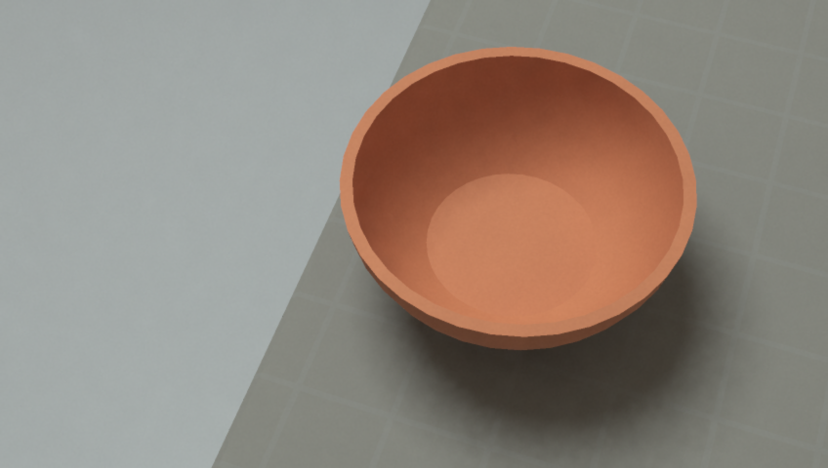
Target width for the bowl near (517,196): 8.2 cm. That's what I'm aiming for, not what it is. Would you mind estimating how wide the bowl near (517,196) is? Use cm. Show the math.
Distance from the camera ≈ 28.0 cm
Edges: (368, 270), (669, 120)
Size in the image = √((669 − 368)² + (270 − 120)²) = 336 px
Focal length ≈ 1210 px
Actual size = distance from the camera × size in the image / focal length = 28.0 × 336 / 1210 = 7.8 cm
